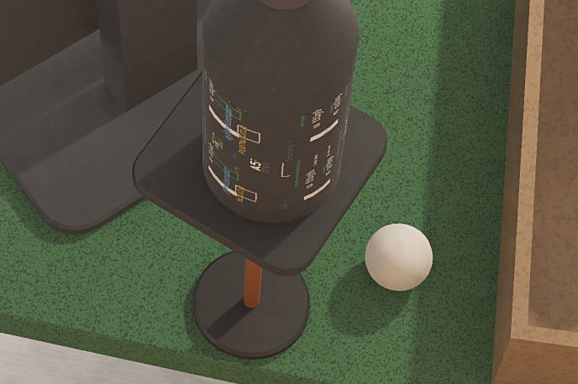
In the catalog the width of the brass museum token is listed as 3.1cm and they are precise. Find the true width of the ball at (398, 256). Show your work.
Distance from the camera ≈ 103.4 cm
Opposite edges: (365, 257), (432, 257)
Span in the image = 432 - 365 = 67 px
Focal length ≈ 1760 px
Real span = distance from the camera · span in the image / focal length = 103.4 · 67 / 1760 = 3.9 cm
